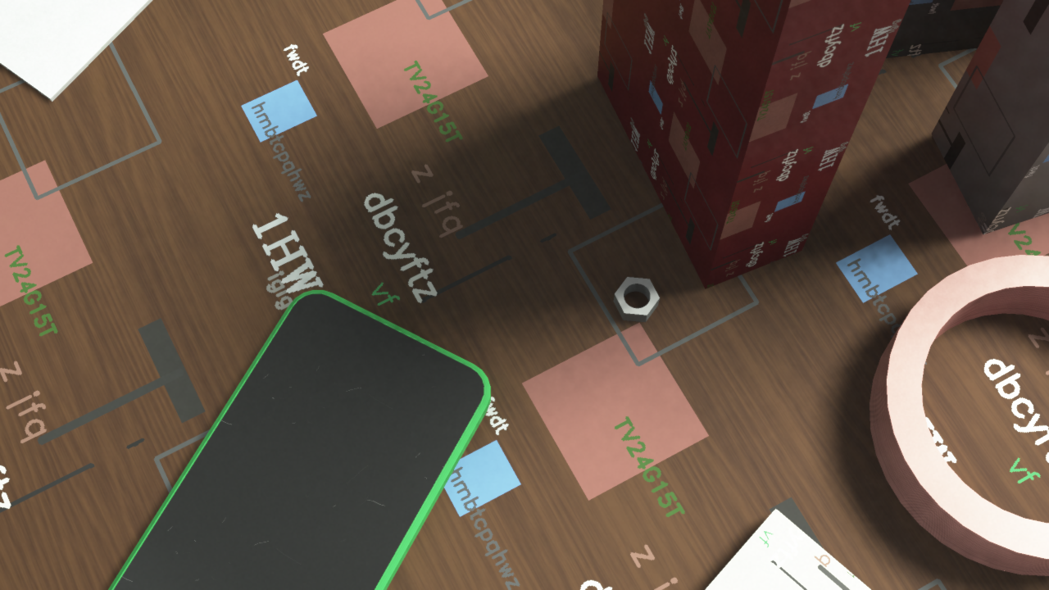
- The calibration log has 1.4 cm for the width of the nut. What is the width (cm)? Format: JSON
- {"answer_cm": 1.4}
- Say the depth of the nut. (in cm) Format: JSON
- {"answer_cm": 45.3}
